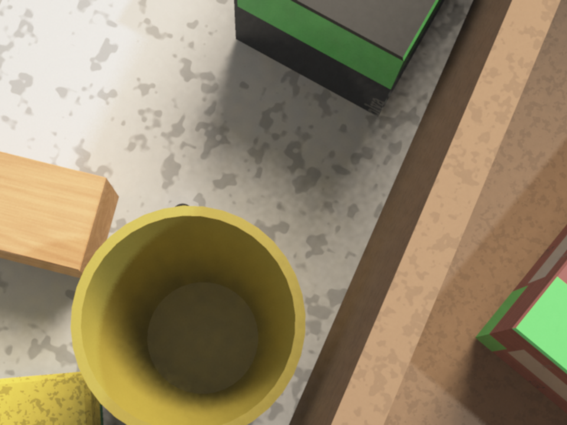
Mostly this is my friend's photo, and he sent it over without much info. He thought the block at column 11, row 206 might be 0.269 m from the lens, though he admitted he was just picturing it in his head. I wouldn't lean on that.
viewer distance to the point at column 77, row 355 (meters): 0.281
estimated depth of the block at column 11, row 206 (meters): 0.344
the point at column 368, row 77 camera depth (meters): 0.355
